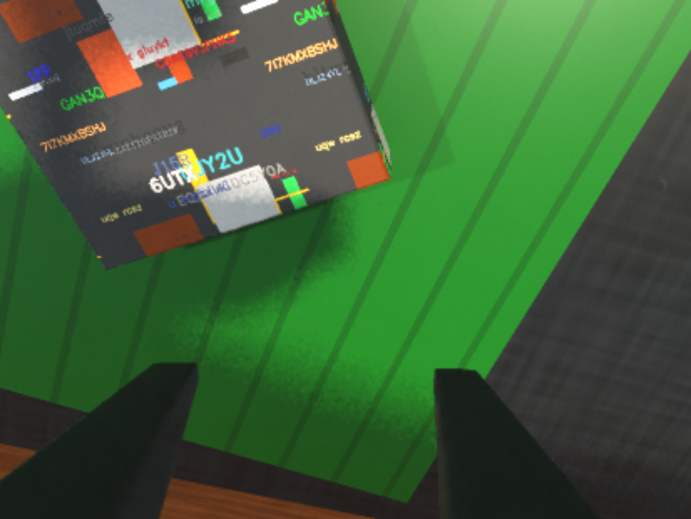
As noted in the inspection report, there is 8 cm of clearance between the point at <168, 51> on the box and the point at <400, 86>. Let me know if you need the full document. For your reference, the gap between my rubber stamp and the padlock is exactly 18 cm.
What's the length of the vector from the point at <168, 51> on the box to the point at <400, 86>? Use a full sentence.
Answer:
The point at <168, 51> on the box and the point at <400, 86> are 8 cm apart.
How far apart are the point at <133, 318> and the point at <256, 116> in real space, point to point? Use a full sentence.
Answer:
Measured point to point, the point at <133, 318> and the point at <256, 116> are 12.4 cm apart.
